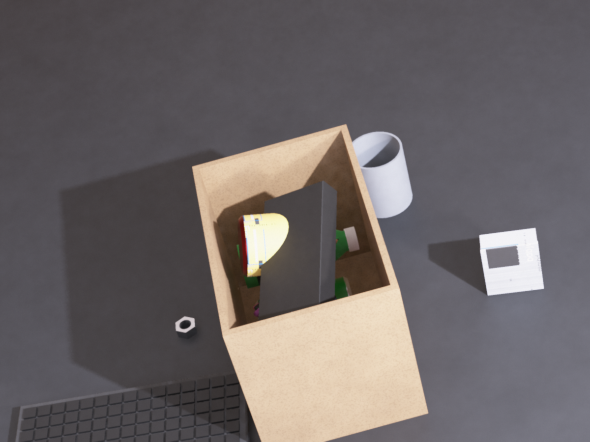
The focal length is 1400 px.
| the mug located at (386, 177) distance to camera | 6.2 ft |
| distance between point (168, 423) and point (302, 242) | 1 ft |
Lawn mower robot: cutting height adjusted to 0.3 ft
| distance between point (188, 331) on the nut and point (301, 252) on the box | 0.9 ft |
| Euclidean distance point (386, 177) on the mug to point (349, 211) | 0.3 ft |
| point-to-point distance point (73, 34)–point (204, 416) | 3.1 ft |
